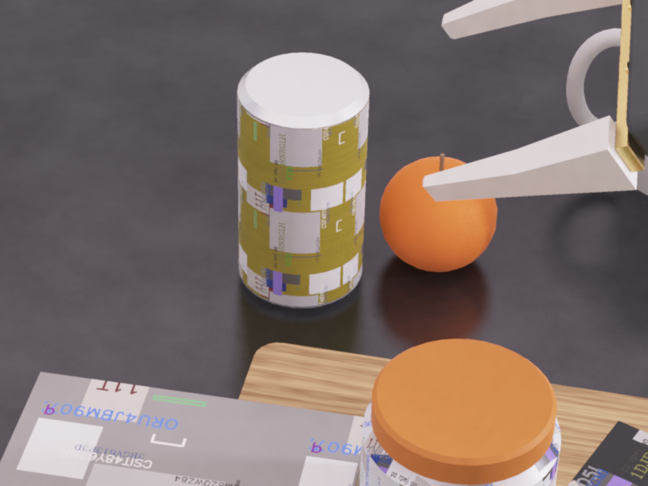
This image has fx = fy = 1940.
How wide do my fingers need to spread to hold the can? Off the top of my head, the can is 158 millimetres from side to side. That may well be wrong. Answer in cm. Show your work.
Distance from the camera ≈ 98.9 cm
Opposite edges: (238, 180), (365, 180)
Size in the image = 365 − 238 = 127 px
True size = distance from the camera × size in the image / focal length = 98.9 × 127 / 1940 = 6.5 cm
